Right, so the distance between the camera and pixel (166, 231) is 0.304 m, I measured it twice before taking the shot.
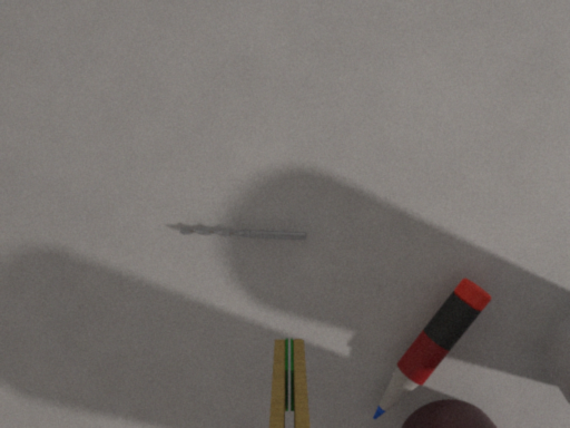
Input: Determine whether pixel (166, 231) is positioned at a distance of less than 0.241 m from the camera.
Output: No.
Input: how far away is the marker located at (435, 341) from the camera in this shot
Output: Seen from the camera, the marker located at (435, 341) lies at a depth of 0.295 m.
